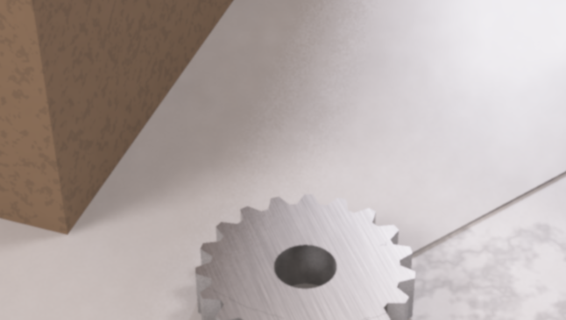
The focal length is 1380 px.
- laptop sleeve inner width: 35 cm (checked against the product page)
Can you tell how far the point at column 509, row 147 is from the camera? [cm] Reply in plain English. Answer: Along the camera's viewing axis, the point at column 509, row 147 is 38.4 cm out.
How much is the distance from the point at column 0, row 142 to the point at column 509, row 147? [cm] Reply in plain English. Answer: From the point at column 0, row 142 to the point at column 509, row 147 it is 13.9 cm.
